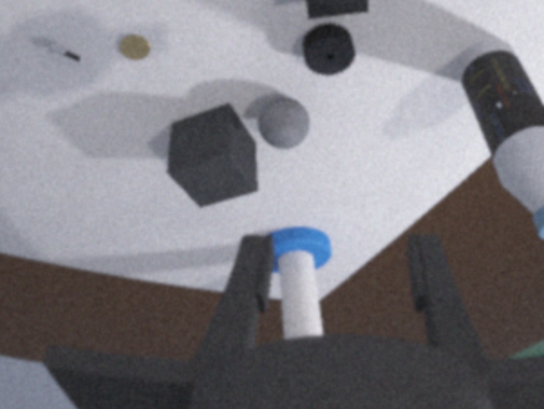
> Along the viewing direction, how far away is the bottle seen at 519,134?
About 307 mm.
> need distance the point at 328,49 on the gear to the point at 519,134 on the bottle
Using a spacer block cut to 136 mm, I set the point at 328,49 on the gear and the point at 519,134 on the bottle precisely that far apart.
Using the given value, 136 mm.
